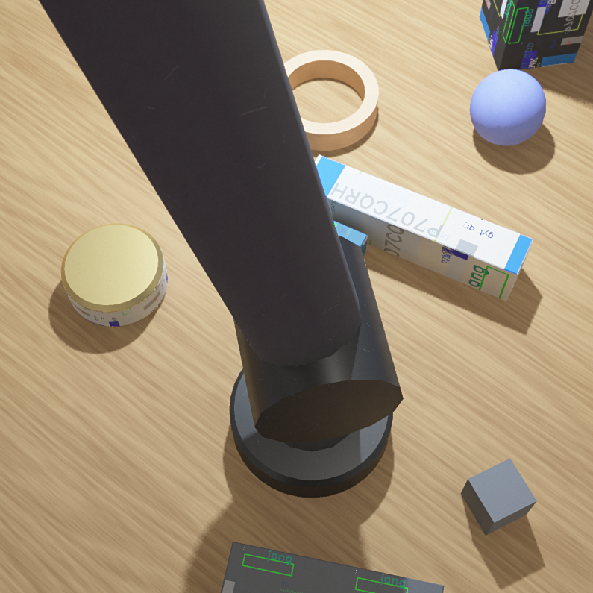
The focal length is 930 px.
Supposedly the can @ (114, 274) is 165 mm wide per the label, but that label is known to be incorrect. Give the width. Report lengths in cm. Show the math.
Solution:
Distance ≈ 75.8 cm
Opposite edges: (65, 291), (164, 258)
Apparent size = √((164 − 65)² + (291 − 258)²) = 104 px
True size = distance × apparent size ÷ focal length = 75.8 × 104 ÷ 930 = 8.5 cm
